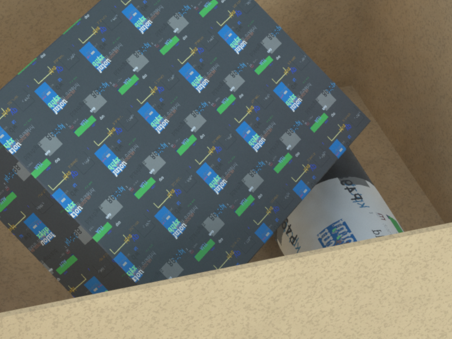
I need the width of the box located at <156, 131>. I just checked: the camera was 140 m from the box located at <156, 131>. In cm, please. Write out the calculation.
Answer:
140 m can't be right, so I'll go by the picture.
Depth ~ 157.0 cm
Edges: (58, 38), (260, 248)
Size in the image = sqrt((260 - 58)**2 + (248 - 38)**2) = 291 px
Focal length ~ 2230 px
Physical size = depth * size in the image / focal length = 157.0 * 291 / 2230 = 20.5 cm
